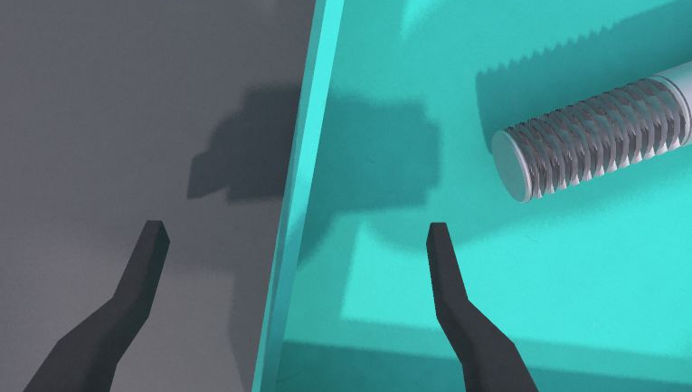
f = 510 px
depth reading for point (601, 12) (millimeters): 135
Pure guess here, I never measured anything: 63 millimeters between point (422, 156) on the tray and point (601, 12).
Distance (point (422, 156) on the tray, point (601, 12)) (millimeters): 60
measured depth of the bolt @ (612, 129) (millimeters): 120
